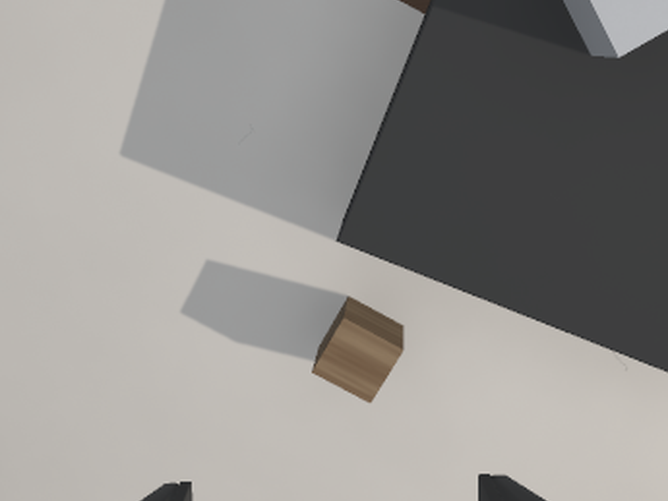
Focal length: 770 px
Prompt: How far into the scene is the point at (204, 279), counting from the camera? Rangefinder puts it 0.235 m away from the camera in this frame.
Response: 0.235 m

